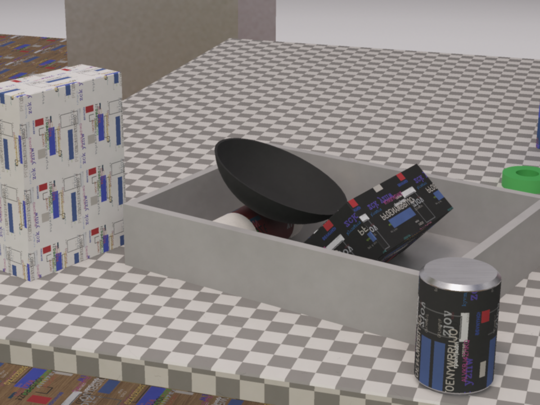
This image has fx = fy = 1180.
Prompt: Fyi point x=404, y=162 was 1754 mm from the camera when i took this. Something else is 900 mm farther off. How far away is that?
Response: 2654 mm.

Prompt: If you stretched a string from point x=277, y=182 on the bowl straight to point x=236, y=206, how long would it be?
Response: 119 mm.

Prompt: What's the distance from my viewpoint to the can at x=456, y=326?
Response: 1051 mm.

